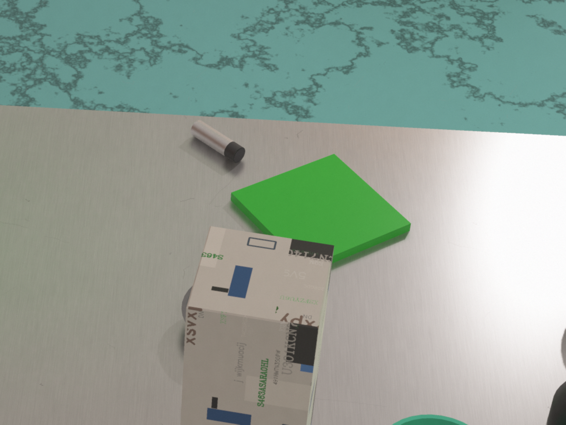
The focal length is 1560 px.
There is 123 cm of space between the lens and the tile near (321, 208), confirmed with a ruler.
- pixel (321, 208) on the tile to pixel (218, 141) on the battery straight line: 11.1 cm
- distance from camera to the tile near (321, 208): 123 cm
